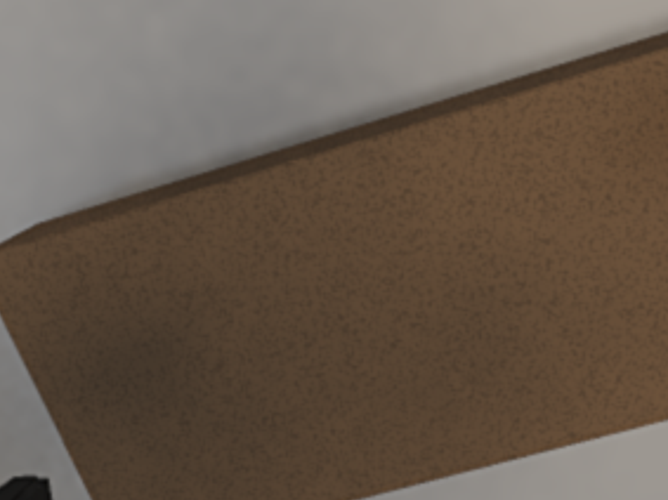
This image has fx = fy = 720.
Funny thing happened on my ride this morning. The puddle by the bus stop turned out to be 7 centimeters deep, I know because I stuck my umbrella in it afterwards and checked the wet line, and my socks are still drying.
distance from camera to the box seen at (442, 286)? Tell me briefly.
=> Somewhere near 20 centimeters.
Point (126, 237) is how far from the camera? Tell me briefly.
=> The depth is 21 centimeters.
